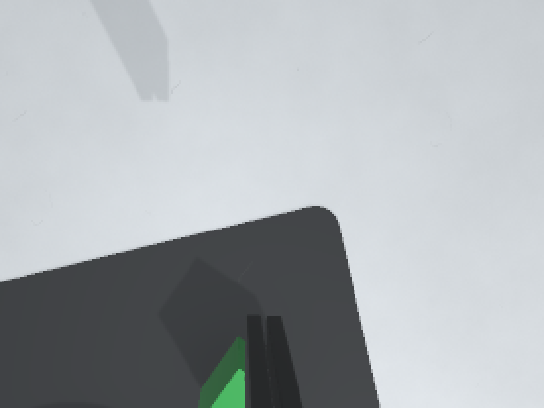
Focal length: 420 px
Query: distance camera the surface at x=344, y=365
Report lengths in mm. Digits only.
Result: 219
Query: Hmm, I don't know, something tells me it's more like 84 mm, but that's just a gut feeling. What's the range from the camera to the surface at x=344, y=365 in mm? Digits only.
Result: 219
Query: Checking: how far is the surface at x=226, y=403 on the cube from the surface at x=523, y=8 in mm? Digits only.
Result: 229
